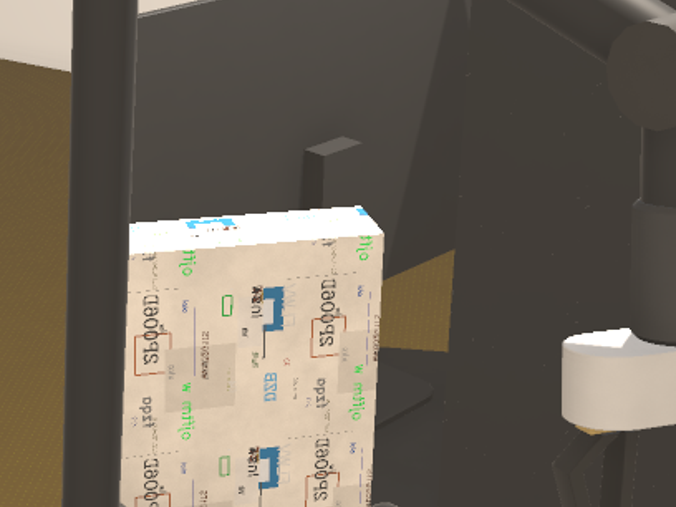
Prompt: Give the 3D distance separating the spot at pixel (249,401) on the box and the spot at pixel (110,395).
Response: About 15 cm

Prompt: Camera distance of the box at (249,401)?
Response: About 135 cm

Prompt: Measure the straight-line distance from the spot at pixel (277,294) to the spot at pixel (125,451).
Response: About 17 cm

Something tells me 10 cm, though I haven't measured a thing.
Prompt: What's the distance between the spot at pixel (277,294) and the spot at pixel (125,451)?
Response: About 17 cm

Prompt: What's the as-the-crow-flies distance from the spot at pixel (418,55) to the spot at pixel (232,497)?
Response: About 53 cm

